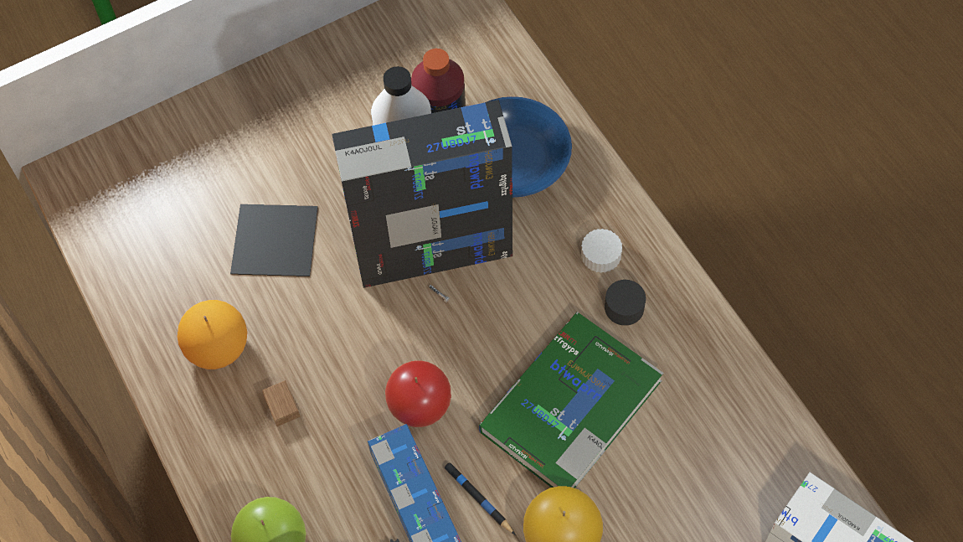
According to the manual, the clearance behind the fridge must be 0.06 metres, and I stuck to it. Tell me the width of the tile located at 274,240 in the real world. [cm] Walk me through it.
Depth ≈ 170.3 cm
Edge pixels: (235, 239), (313, 241)
Apparent span = √((313 − 235)² + (241 − 239)²) = 78 px
Focal length ≈ 1460 px
True span = depth × apparent span ÷ focal length = 170.3 × 78 ÷ 1460 = 9.1 cm
